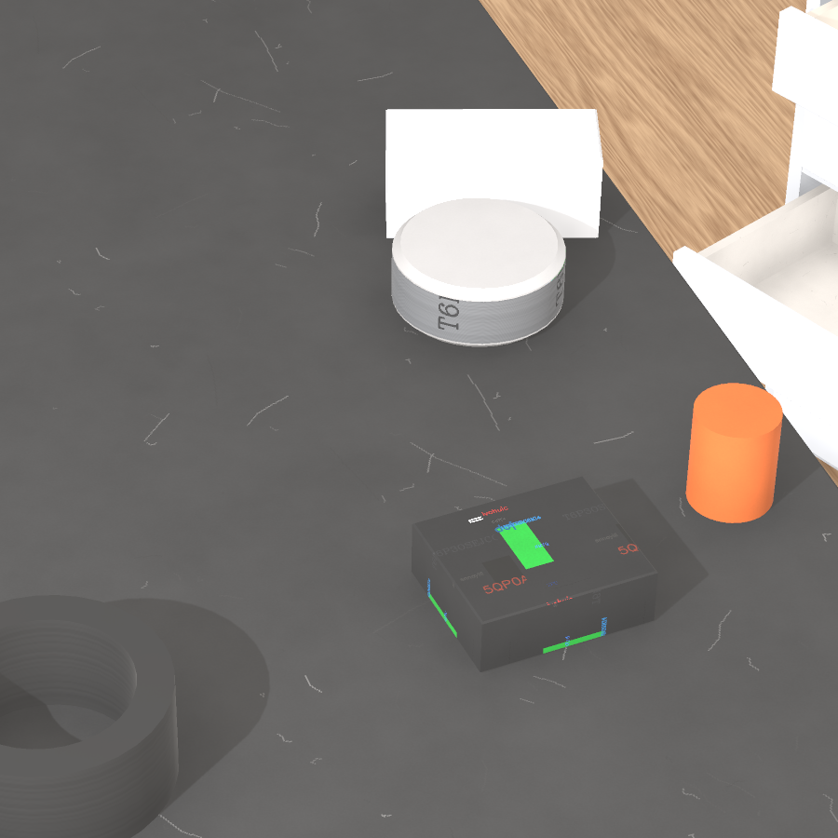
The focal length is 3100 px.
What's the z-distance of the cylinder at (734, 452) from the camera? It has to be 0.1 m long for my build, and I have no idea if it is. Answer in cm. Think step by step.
Actual size ≈ 6.2 cm
Edges: (725, 521), (741, 384)
Size in pixels = √((741 - 725)² + (521 - 384)²) = 138 px
Distance = focal length × actual size / size in pixels = 3100 × 6.2 / 138 = 139.3 cm
